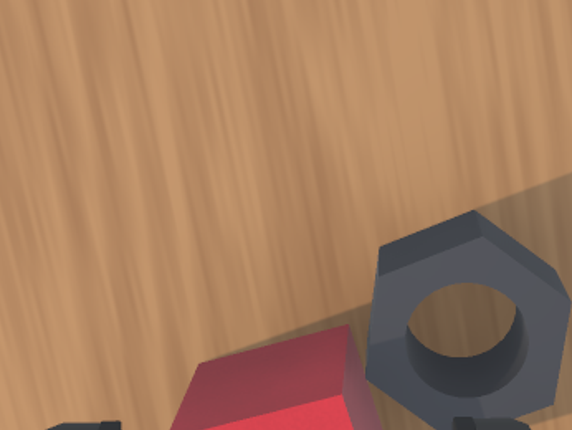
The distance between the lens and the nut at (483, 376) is 21.8 cm.
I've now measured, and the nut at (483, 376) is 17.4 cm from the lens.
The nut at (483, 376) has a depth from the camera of 17.4 cm.
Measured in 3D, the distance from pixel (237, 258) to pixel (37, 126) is 4.3 cm.
